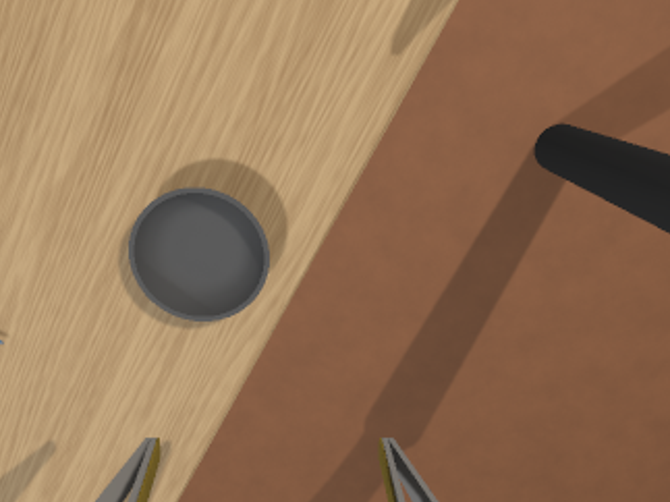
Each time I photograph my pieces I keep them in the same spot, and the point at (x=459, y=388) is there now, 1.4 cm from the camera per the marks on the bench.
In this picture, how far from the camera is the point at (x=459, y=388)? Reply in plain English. That 1.4 cm doesn't fit this picture. I'd estimate 131.4 cm.
